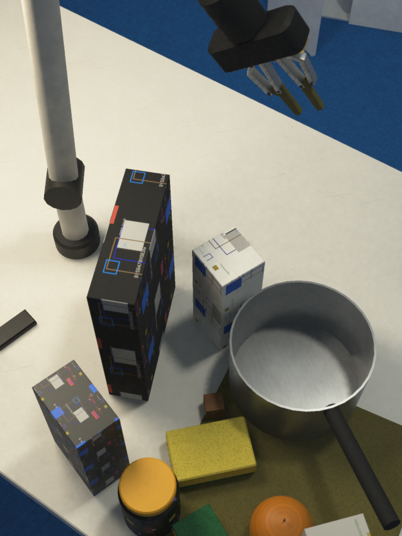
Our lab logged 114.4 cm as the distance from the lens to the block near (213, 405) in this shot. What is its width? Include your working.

Distance from the camera = 114.4 cm (given)
Edge pixels: (204, 406), (223, 403)
Span in pixels = √((223 − 204)² + (406 − 403)²) = 19 px
Focal length ≈ 810 px
Actual span = distance from the camera × span in pixels ÷ focal length = 114.4 × 19 ÷ 810 = 2.7 cm
